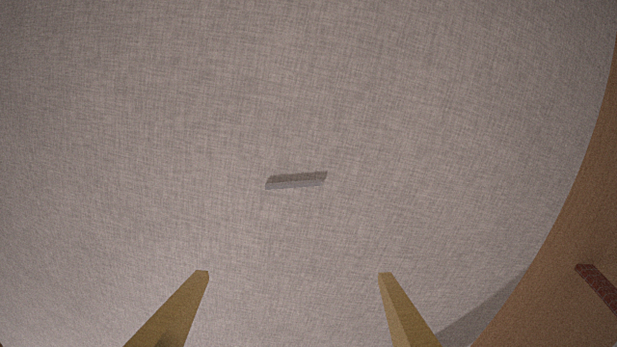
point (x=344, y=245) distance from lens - 25 cm
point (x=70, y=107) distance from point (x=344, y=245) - 27 cm
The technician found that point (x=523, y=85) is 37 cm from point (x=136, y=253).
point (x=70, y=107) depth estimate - 19 cm
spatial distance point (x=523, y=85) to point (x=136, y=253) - 37 cm
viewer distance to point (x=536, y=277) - 115.5 cm
